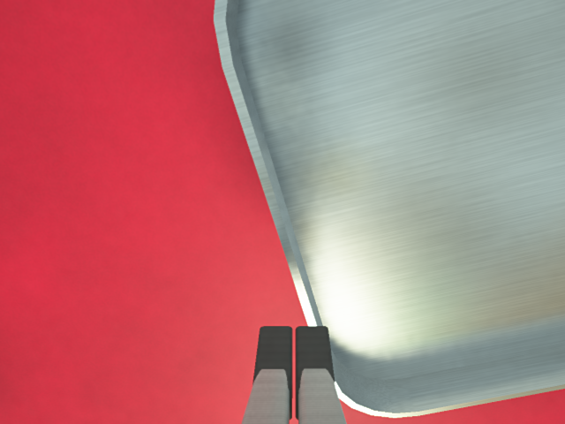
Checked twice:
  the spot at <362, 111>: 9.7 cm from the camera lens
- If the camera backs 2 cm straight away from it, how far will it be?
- 11.7 cm.
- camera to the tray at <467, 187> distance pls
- 10.6 cm.
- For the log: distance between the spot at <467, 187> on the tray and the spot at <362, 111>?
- 4.4 cm.
